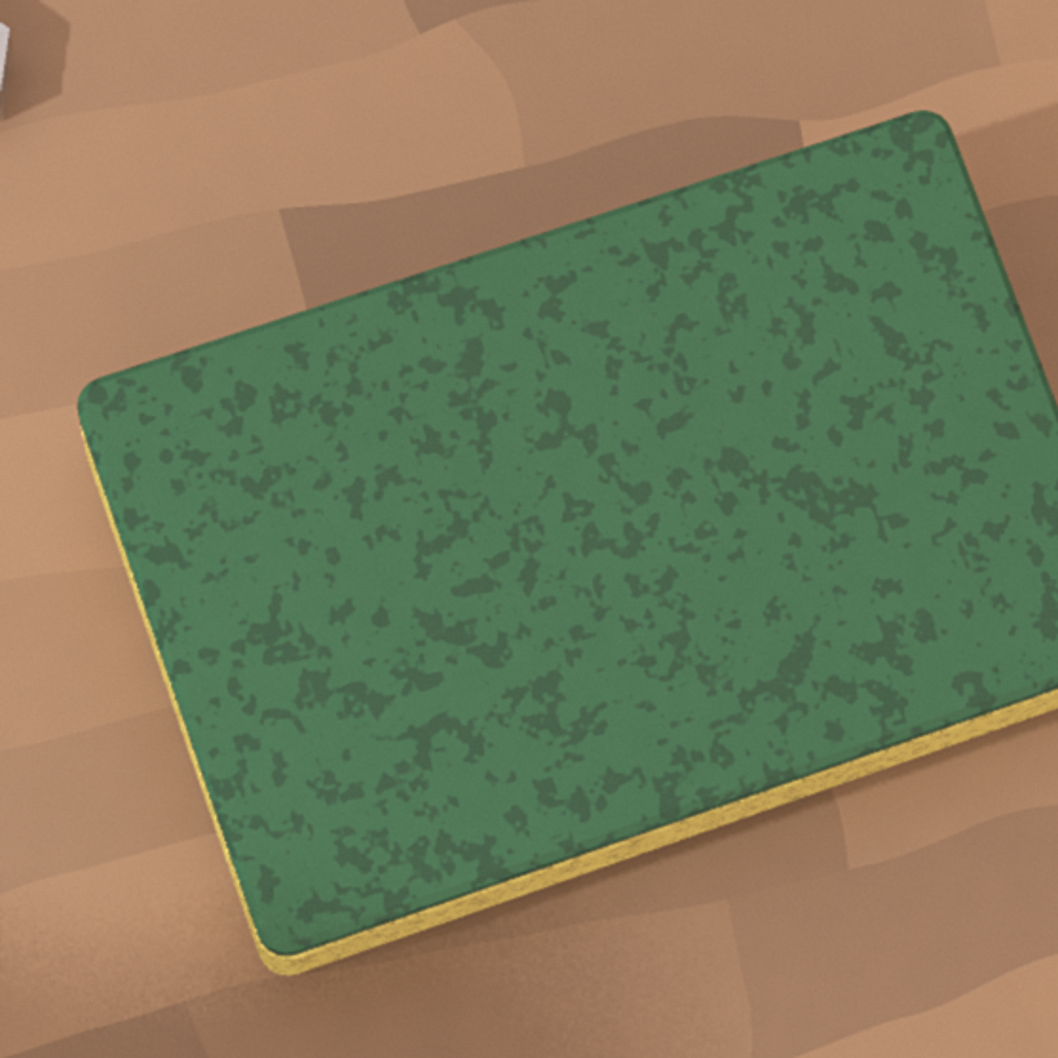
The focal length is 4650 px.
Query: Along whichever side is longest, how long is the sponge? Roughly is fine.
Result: Approximately 11 cm.
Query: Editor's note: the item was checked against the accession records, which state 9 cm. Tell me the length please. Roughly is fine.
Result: 9 cm.
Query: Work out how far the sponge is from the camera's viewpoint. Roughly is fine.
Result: Approximately 45 cm.
